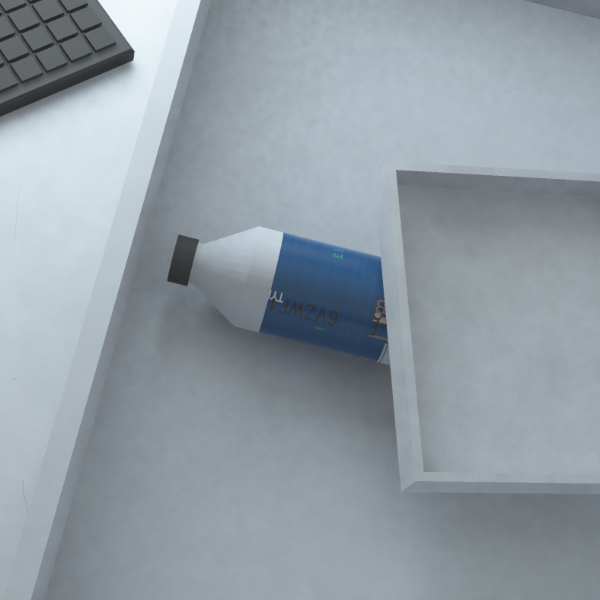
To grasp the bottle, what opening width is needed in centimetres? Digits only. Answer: 6.3
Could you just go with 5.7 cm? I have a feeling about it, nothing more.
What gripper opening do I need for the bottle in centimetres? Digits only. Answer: 6.3
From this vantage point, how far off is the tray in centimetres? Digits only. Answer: 99
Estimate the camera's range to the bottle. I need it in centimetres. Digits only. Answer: 98.4
